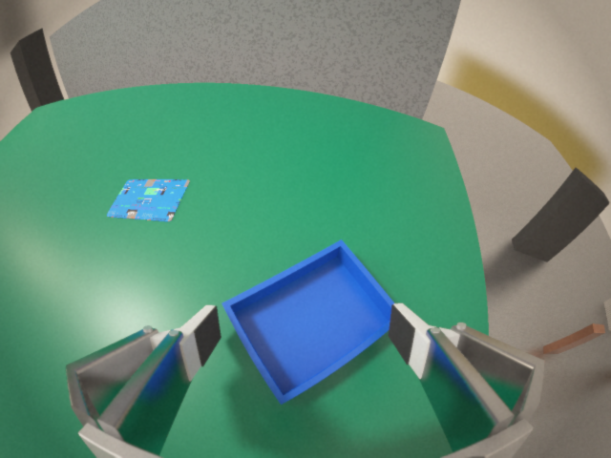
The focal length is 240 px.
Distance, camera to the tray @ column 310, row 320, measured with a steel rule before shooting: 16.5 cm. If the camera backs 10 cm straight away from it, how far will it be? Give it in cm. 26.5 cm.
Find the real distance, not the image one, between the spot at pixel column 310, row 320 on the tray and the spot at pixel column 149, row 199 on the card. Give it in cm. ~20.9 cm.
